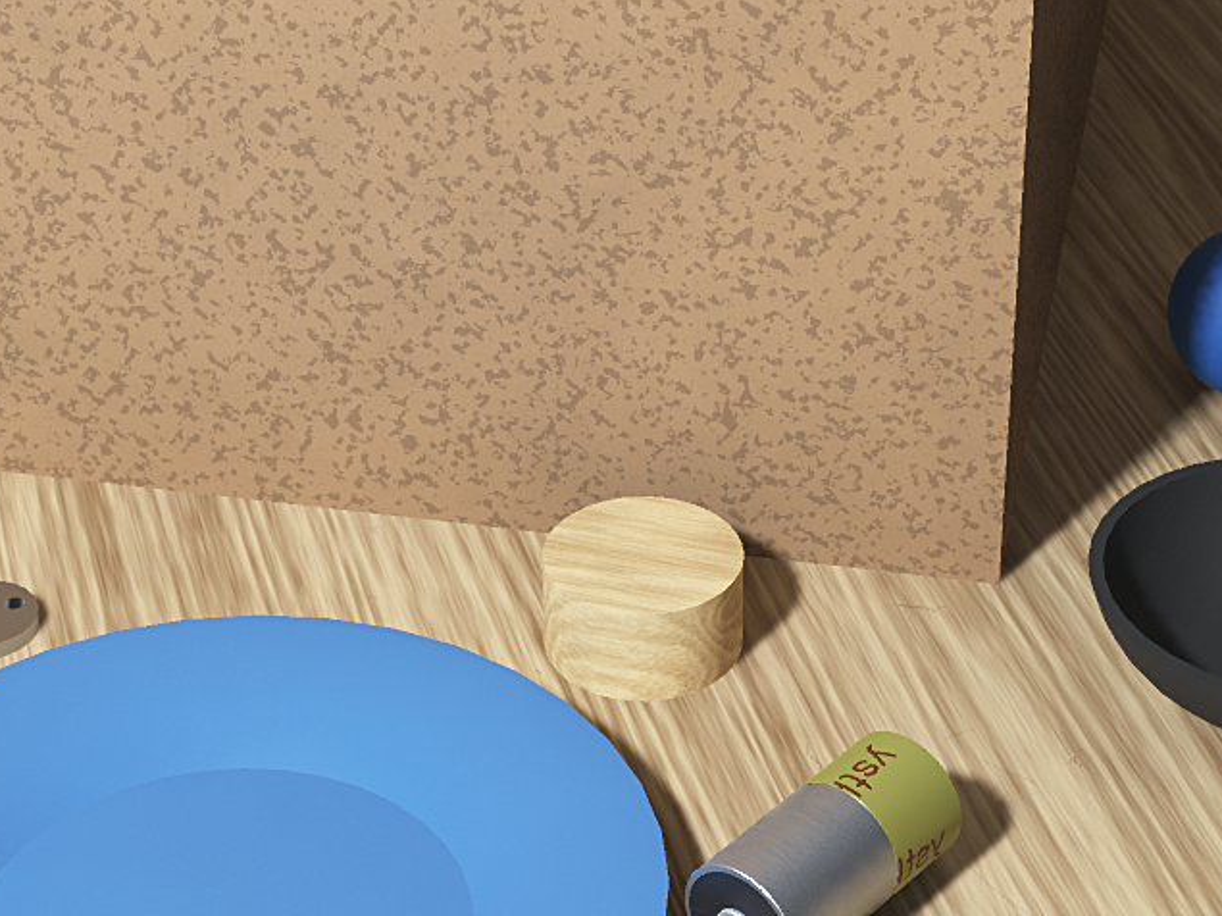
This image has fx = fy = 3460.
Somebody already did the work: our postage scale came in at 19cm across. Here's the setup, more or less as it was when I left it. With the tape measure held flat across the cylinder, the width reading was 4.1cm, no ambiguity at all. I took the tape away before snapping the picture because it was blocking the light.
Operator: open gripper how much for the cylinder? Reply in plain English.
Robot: 4.1cm
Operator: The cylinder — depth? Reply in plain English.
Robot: It's 71.2cm away.
